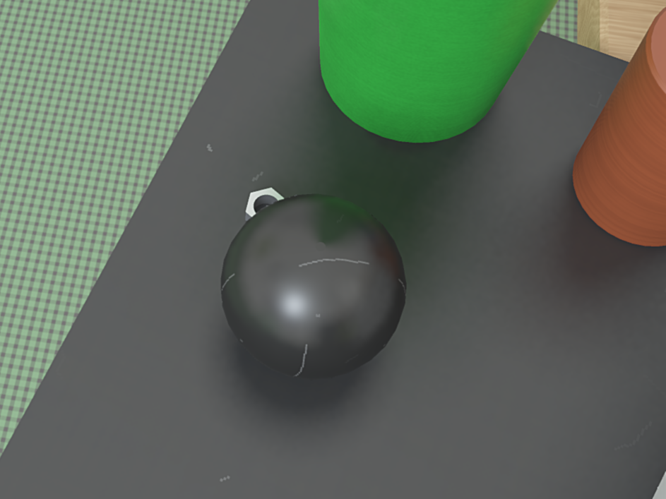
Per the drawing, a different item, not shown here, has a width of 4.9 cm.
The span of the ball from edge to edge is 4.1 cm.
